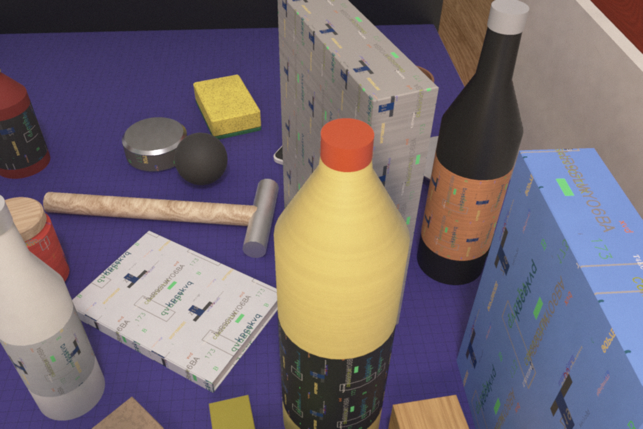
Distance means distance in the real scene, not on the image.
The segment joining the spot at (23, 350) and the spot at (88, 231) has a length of 0.267 meters.
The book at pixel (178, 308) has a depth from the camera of 0.615 meters.
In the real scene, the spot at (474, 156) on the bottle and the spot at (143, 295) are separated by 0.36 meters, point to point.
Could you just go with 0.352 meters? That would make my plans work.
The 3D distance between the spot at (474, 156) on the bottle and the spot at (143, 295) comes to 0.36 meters.
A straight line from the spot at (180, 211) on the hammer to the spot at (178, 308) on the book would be 0.142 meters long.
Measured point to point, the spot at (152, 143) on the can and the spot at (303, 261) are 0.488 meters apart.
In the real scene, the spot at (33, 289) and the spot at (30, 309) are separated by 0.015 meters, point to point.
